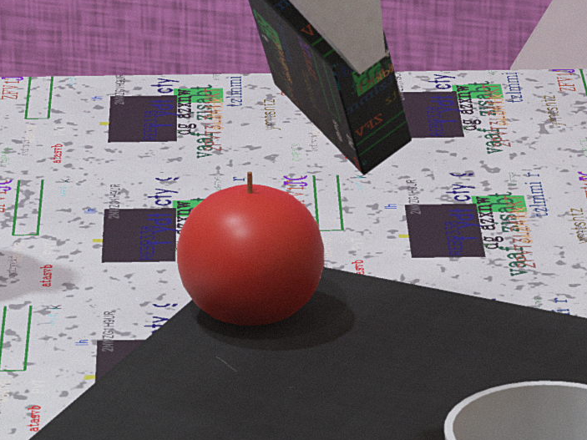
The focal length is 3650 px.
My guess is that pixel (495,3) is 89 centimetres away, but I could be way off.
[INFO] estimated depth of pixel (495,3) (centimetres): 389
